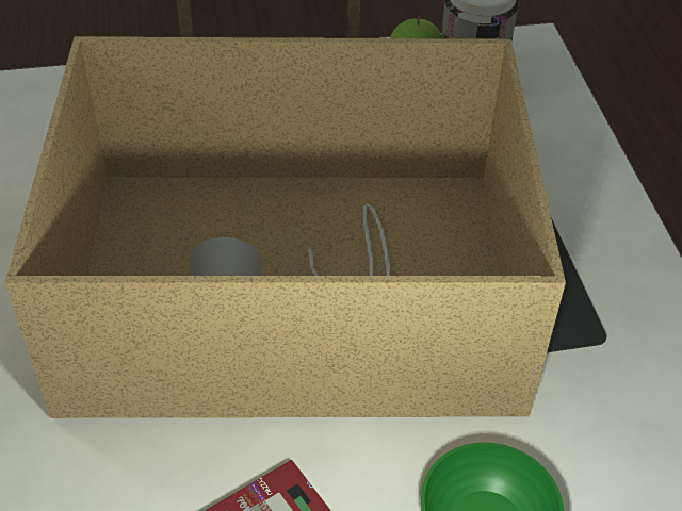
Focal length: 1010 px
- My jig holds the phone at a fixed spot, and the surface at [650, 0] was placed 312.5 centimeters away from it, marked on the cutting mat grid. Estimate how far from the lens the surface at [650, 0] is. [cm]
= 312.5
